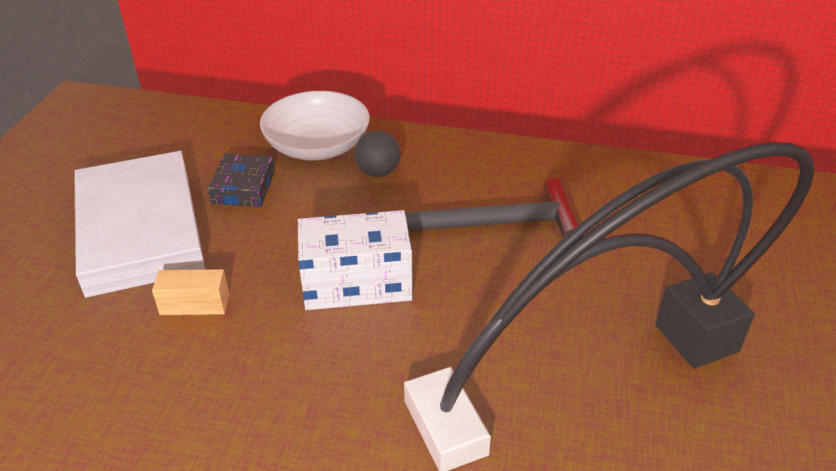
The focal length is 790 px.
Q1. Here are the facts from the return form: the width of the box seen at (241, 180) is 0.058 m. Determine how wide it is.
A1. 0.058 m

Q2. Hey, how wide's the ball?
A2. 0.047 m

